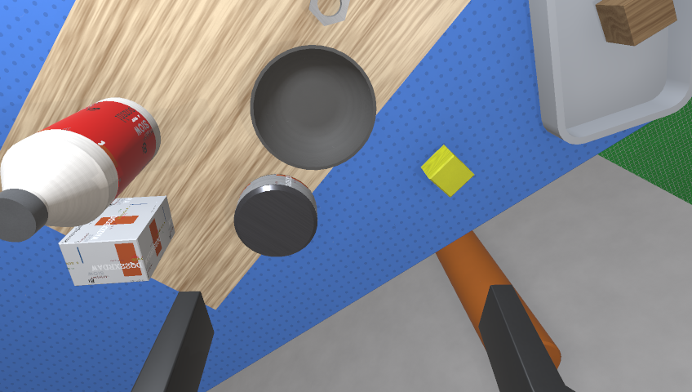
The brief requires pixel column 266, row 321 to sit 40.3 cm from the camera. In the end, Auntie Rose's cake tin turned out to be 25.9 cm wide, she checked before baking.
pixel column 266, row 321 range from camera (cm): 51.8
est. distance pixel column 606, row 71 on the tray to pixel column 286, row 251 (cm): 37.6
